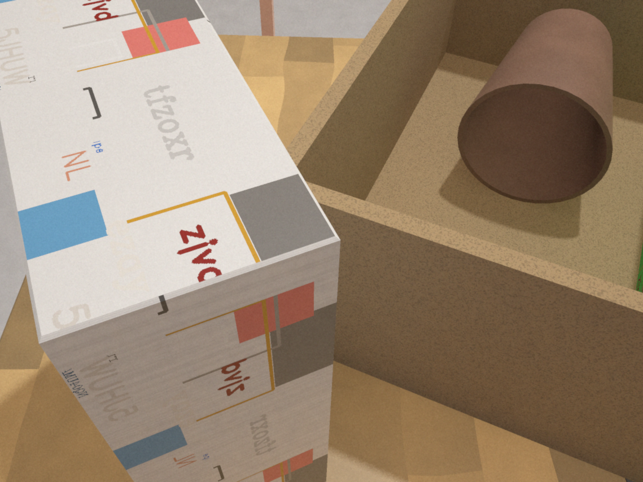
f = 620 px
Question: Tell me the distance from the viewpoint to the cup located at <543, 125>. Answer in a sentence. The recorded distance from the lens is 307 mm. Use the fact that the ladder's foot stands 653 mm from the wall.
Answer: No need to estimate: it's 307 mm.

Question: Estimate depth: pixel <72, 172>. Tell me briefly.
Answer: Depth: 93 mm.

